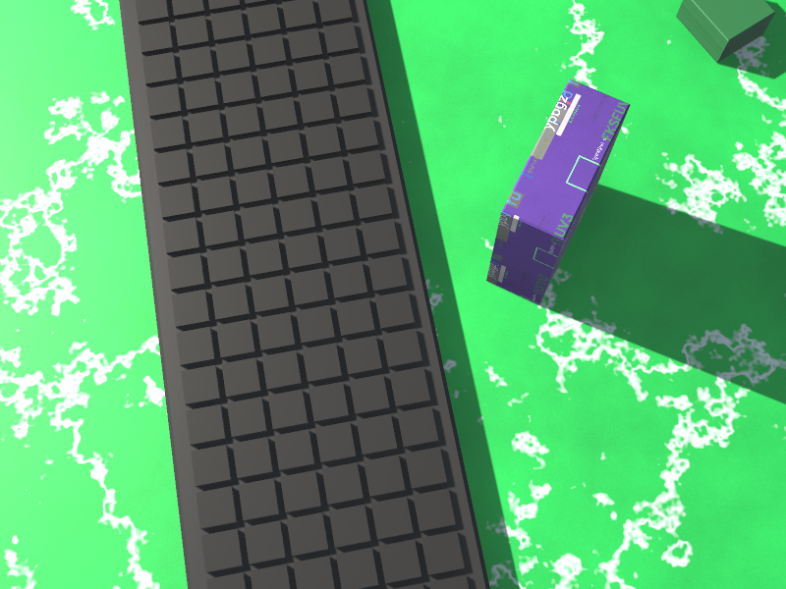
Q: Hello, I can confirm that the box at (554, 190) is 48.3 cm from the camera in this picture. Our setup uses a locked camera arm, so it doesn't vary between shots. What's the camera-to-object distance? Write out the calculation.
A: Distance from the camera = 48.3 cm, as given
No estimate is needed, so the answer is 48.3 cm.
